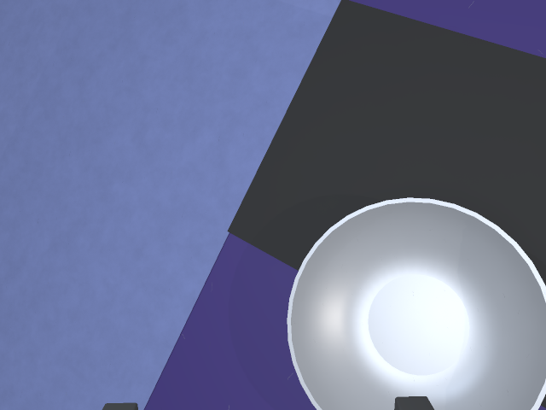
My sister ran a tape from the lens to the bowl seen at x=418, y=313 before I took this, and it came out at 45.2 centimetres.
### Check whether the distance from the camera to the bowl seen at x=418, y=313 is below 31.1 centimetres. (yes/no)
No

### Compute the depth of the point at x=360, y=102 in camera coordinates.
50.7 centimetres

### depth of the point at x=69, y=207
195.6 centimetres

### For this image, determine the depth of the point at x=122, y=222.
185.7 centimetres

